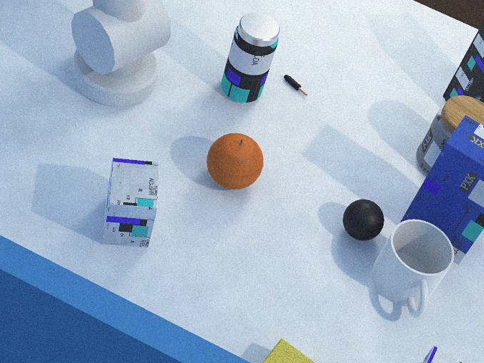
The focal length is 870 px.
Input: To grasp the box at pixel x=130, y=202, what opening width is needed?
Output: It's about 6 centimetres across.
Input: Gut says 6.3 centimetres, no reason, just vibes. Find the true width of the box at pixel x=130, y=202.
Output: Close to 6 centimetres.
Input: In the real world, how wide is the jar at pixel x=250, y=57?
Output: The jar at pixel x=250, y=57: about 6.3 centimetres.
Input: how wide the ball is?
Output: Around 5.5 centimetres, I'd say.
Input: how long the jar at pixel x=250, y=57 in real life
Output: Somewhere around 14.1 centimetres.
